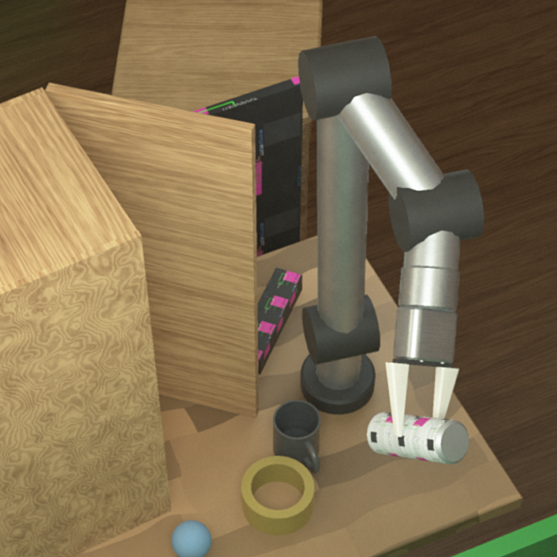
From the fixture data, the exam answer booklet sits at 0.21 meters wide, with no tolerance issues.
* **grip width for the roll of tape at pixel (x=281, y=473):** 0.1 meters
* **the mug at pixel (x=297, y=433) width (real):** 0.07 meters
